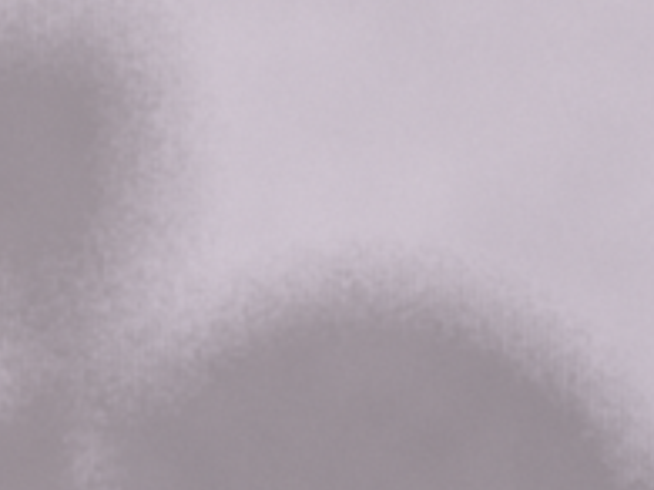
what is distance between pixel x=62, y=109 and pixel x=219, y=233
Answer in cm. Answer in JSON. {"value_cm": 3}
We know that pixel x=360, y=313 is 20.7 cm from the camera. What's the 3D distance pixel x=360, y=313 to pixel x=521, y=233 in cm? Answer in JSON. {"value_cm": 2.6}
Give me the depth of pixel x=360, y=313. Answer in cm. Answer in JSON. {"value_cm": 20.7}
